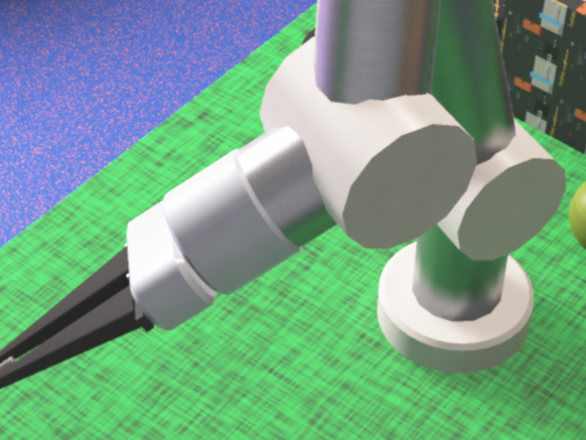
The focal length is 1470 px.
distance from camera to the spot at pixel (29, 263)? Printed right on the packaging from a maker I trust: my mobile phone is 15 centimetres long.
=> 122 centimetres.
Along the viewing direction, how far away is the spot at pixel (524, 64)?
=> 132 centimetres.
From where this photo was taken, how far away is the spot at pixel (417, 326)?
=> 113 centimetres.
